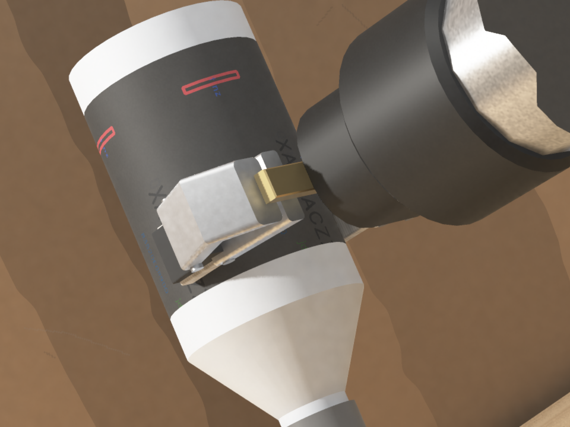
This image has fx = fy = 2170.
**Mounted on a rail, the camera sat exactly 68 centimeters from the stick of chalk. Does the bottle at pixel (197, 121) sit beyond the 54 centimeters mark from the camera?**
Yes.

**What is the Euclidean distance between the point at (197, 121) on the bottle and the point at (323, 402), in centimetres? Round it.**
Approximately 11 centimeters.

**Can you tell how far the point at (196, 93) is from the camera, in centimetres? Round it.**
That's 77 centimeters.

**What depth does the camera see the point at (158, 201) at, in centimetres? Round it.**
It's 77 centimeters away.

